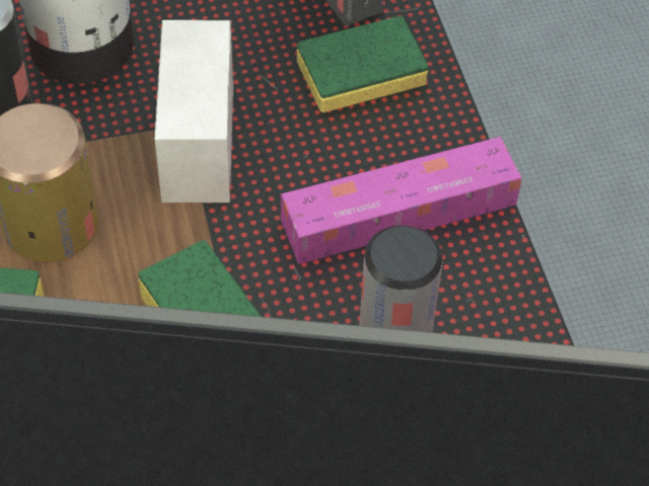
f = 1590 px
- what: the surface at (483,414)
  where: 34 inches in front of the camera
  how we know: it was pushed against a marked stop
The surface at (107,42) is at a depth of 63.3 inches.
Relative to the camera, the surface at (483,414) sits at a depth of 34 inches.
